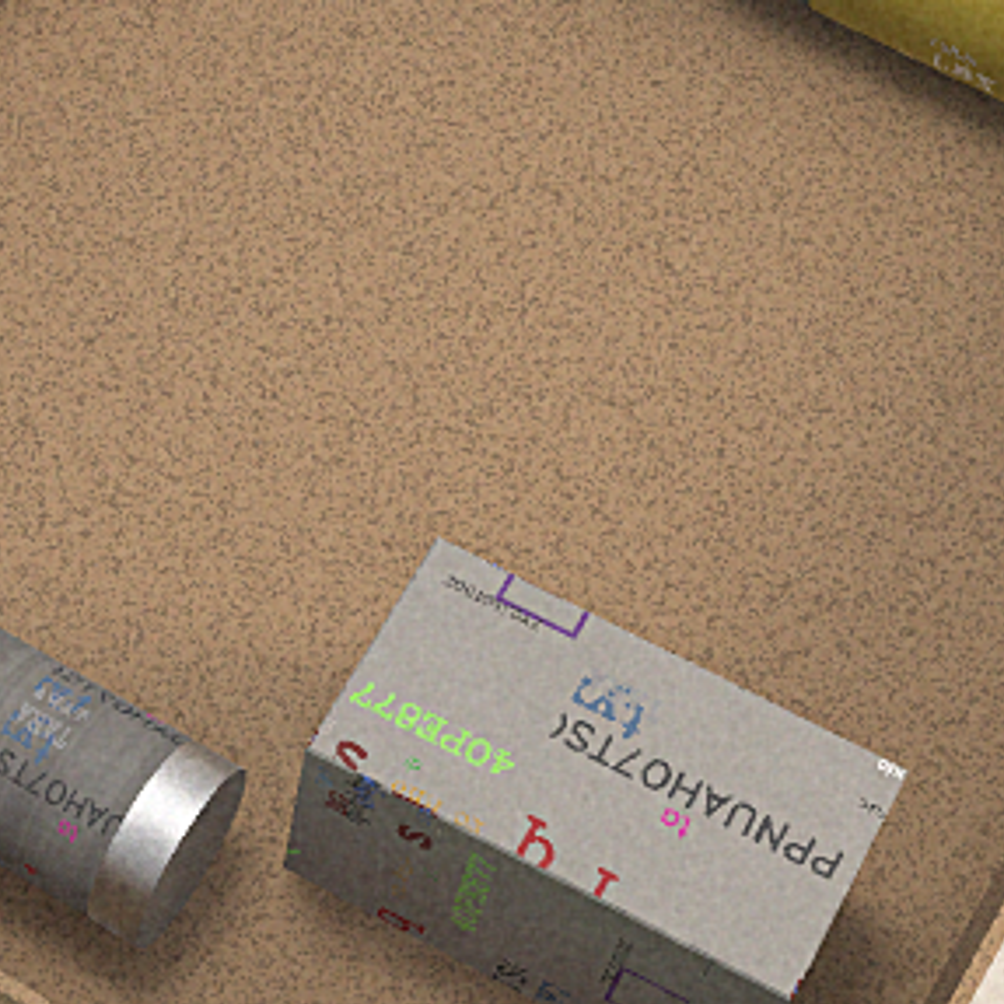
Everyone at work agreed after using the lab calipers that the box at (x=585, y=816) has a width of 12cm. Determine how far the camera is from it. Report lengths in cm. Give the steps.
Real span ≈ 12.0 cm (given)
Edge pixels: (342, 693), (819, 937)
Span in the image = √((819 − 342)² + (937 − 693)²) = 536 px
Focal length ≈ 2760 px
Depth = focal length × real span / span in the image = 2760 × 12.0 / 536 = 61.8 cm
